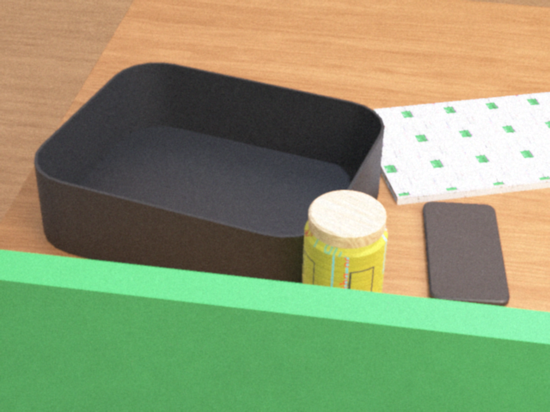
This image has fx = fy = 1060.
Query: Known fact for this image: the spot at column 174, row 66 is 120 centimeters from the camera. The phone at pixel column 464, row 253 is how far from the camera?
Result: 106 centimeters
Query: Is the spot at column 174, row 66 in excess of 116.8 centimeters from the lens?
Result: yes
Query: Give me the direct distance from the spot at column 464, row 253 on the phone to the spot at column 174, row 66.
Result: 39.1 centimeters
